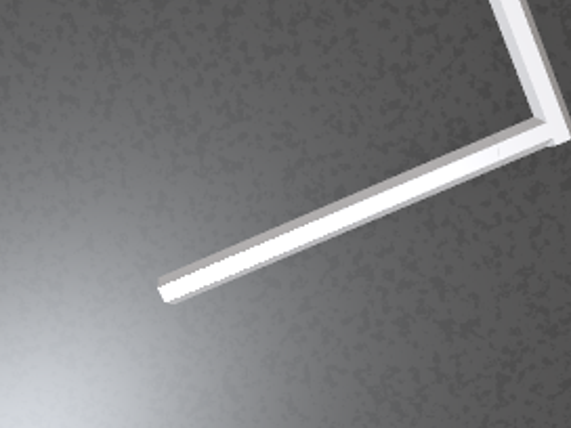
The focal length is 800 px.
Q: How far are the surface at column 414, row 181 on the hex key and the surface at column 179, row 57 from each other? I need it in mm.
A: 49
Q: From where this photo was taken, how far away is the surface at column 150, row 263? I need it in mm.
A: 165
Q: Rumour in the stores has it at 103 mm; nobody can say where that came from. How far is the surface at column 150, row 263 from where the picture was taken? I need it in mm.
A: 165
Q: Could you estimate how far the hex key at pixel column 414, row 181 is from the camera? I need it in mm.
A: 148
